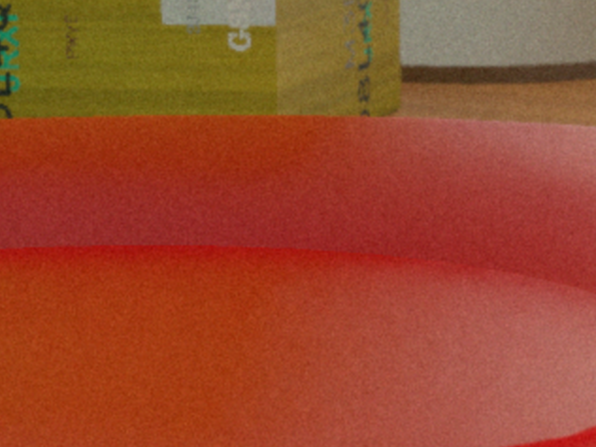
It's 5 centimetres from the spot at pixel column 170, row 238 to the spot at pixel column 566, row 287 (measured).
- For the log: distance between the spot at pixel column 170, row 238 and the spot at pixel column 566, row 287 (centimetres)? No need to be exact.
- 5 centimetres.
